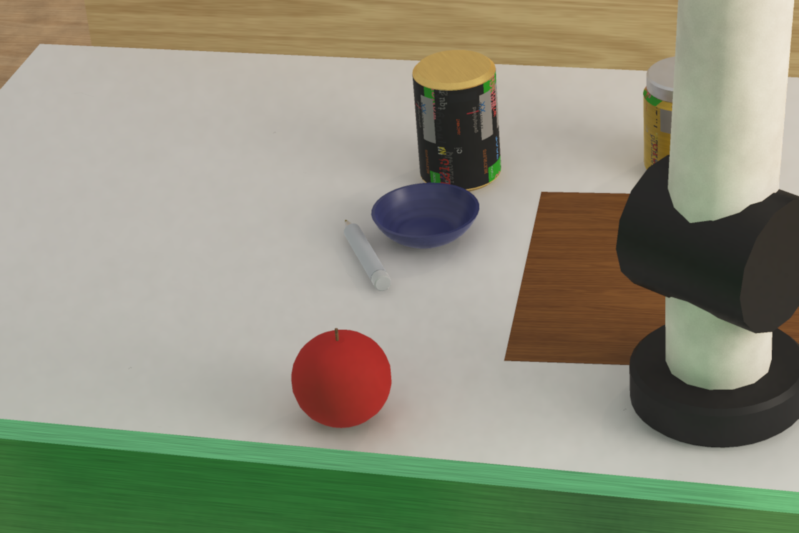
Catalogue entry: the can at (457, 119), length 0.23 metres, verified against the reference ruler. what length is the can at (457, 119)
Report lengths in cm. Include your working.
True size: about 23.0 cm (as stated)
So the length is 23.0 cm.
